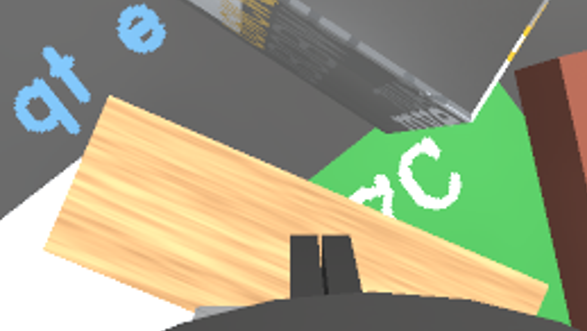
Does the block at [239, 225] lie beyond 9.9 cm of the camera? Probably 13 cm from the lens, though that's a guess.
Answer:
yes
